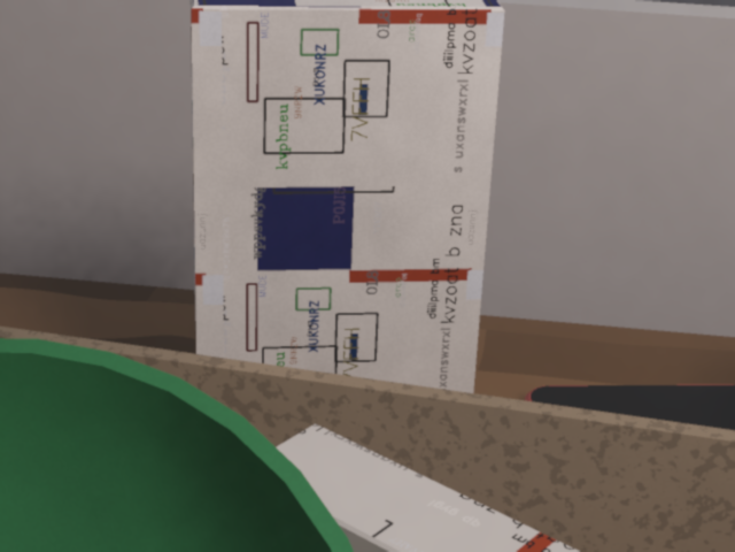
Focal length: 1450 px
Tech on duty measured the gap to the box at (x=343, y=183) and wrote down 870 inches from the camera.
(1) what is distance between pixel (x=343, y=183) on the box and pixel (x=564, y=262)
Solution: 12.4 inches
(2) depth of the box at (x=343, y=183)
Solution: It looks closer to 16 inches, so I'd double-check that 870 inches.
